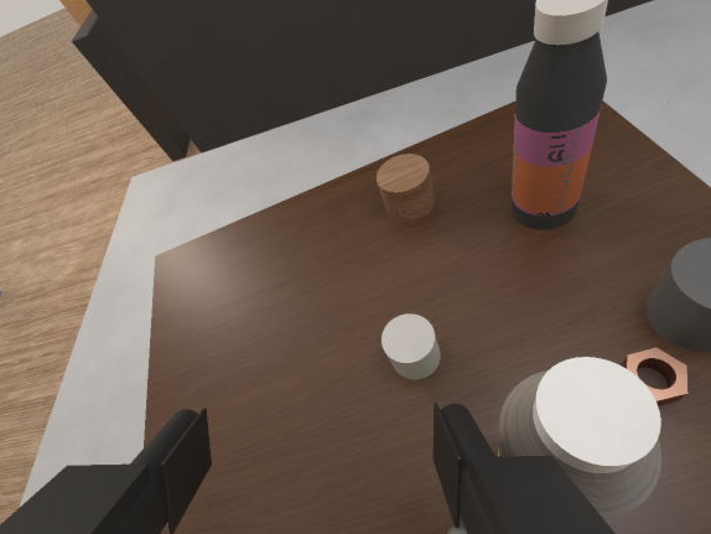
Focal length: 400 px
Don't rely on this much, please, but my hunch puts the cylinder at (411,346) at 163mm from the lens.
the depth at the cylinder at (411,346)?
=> 236mm
